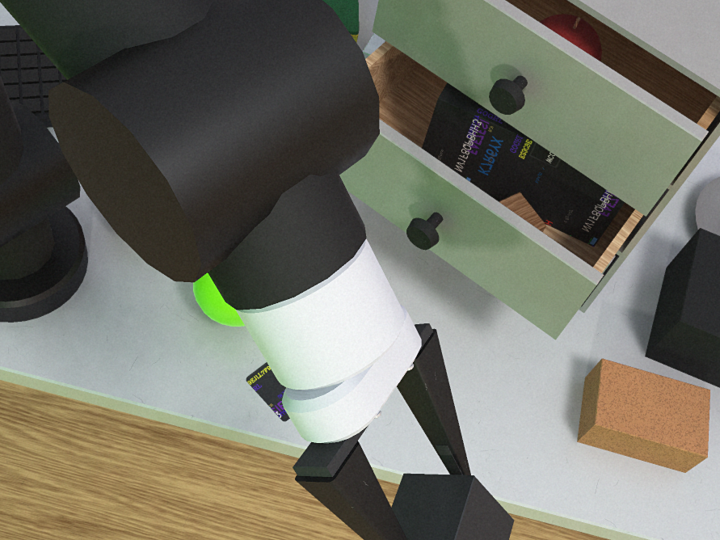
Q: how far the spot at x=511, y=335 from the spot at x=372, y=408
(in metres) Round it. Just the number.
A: 0.49
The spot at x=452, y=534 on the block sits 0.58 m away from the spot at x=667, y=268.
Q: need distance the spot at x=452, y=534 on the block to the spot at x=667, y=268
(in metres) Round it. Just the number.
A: 0.58
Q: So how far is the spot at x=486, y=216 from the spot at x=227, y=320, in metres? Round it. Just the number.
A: 0.25
